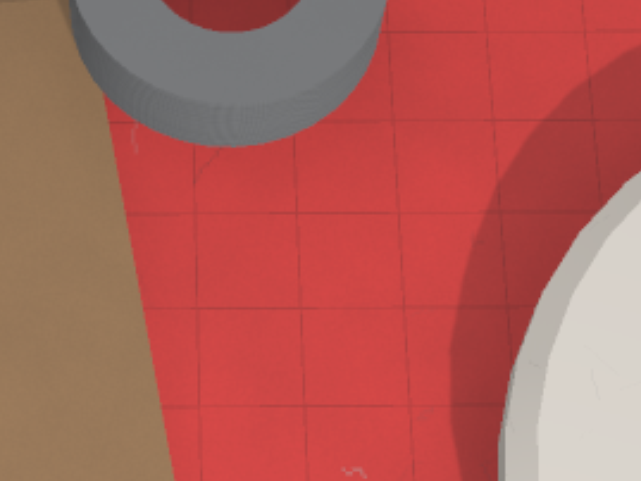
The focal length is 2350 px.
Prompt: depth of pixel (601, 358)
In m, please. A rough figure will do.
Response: 0.43

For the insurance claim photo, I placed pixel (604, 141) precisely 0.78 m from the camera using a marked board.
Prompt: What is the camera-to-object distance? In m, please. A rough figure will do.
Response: 0.78

